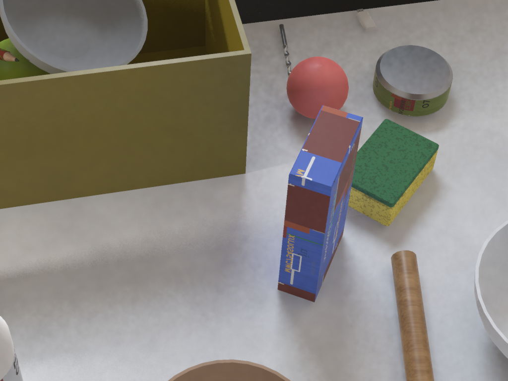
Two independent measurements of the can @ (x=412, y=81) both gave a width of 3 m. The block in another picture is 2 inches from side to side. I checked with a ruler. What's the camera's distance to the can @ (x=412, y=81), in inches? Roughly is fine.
44 inches
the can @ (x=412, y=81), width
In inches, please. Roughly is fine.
It looks closer to 3 inches, so I'd double-check that 3 m.
